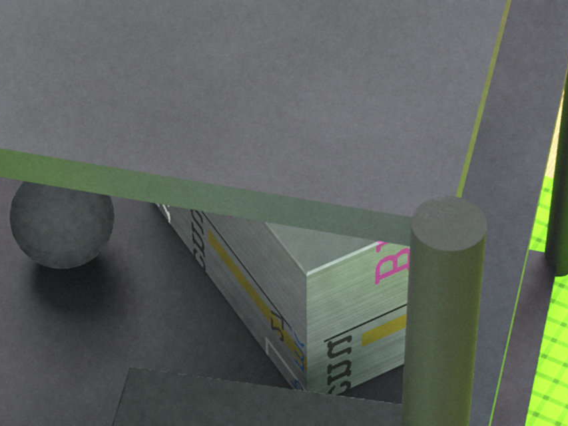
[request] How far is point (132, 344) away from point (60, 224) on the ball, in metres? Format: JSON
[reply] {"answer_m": 0.052}
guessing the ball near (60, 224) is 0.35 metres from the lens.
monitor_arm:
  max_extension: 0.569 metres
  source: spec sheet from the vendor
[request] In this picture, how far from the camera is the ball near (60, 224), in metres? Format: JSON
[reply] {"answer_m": 0.755}
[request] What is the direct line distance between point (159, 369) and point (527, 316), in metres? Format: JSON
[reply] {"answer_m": 0.395}
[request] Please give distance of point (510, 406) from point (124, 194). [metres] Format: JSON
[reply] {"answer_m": 0.621}
